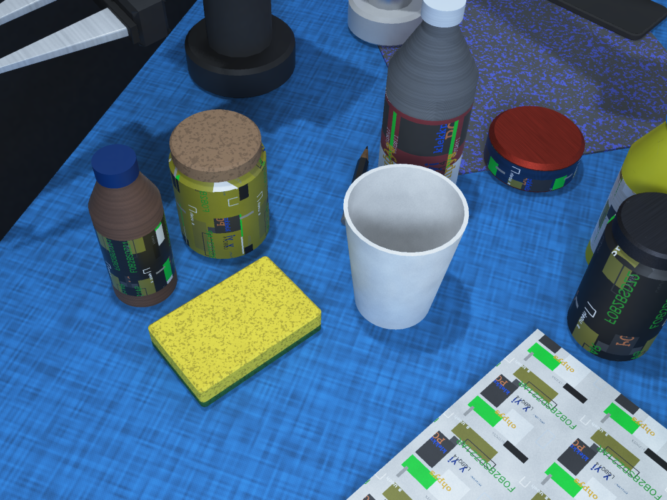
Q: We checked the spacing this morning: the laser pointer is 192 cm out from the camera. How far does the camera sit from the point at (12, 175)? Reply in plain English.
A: Measured from the camera, the point at (12, 175) is 78 cm away.
